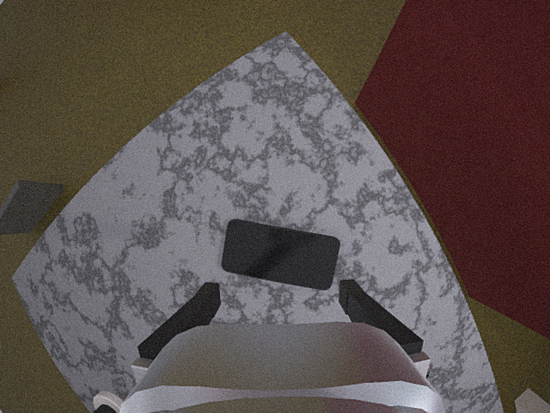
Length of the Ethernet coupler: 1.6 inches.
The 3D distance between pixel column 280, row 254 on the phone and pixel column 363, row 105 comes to 35 inches.
